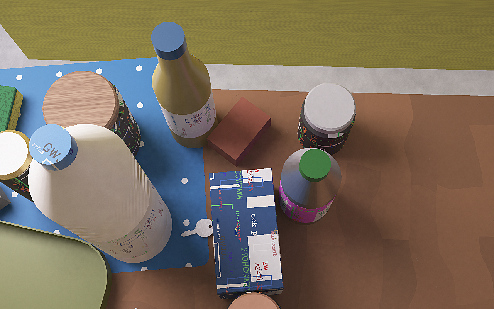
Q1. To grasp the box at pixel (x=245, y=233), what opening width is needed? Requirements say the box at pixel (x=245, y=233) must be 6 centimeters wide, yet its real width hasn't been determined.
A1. The box at pixel (x=245, y=233): about 6.8 centimeters.

